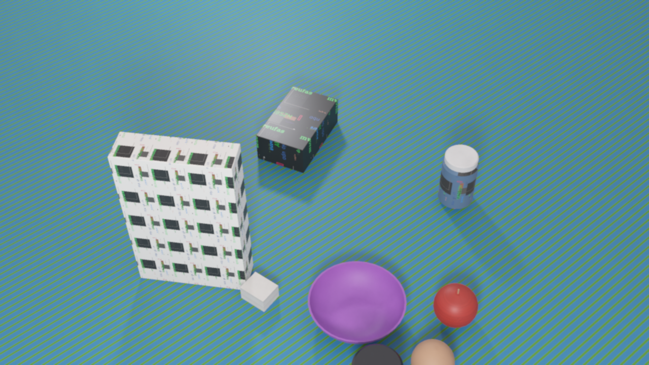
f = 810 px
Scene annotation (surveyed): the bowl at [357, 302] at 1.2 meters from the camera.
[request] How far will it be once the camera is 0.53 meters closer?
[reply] 0.67 meters
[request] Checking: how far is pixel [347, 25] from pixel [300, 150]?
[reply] 0.45 meters
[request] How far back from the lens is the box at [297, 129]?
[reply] 1.39 meters
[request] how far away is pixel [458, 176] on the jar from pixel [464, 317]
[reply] 0.24 meters
